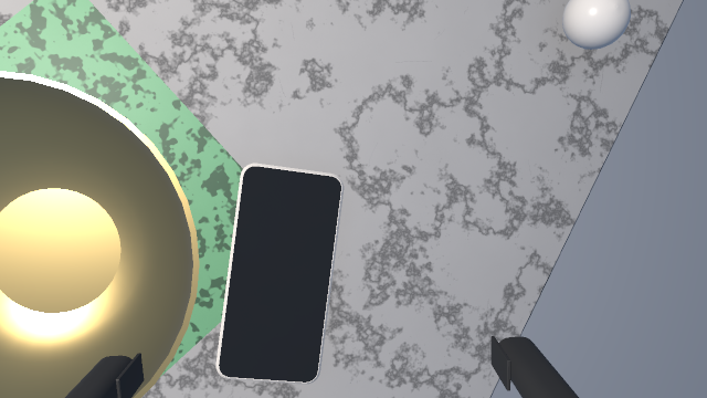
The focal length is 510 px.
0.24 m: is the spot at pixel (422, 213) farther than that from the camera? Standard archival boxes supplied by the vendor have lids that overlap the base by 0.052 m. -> Yes.
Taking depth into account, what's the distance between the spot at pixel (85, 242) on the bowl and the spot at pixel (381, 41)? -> 0.232 m.
